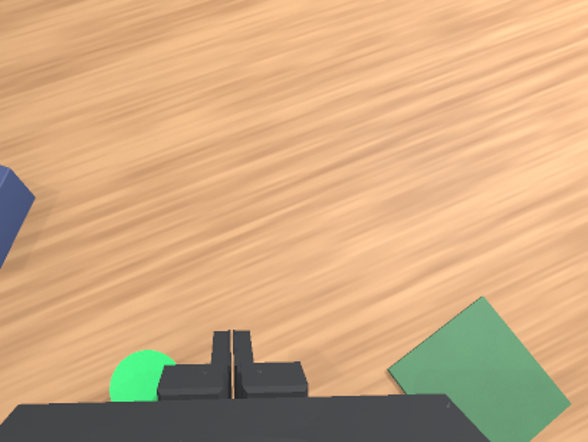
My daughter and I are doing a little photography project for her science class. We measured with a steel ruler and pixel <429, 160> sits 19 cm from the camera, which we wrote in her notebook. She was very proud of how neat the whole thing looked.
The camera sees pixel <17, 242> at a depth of 15 cm.
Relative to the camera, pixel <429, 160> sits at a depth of 19 cm.
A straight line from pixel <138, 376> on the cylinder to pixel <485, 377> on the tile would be 12 cm long.
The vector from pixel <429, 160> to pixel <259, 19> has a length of 9 cm.
